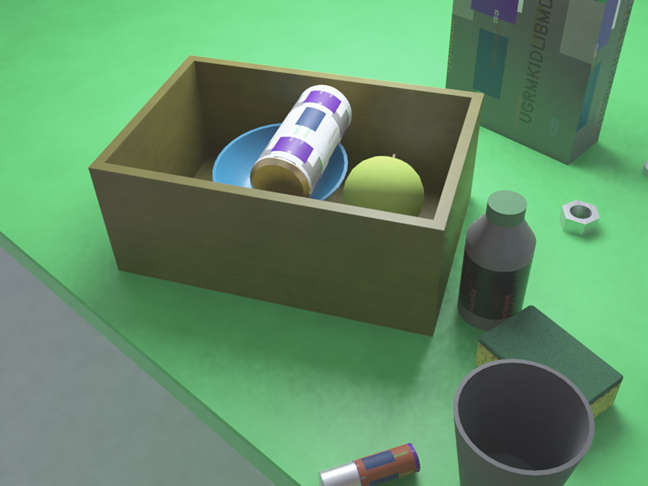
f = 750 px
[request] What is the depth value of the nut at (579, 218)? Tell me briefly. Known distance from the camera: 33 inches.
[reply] Using the given value, 33 inches.
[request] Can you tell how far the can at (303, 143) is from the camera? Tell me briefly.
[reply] The depth is 28.7 inches.
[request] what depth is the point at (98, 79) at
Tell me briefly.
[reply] It's 44.9 inches away.
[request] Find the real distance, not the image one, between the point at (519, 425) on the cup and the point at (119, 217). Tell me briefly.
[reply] 17.2 inches
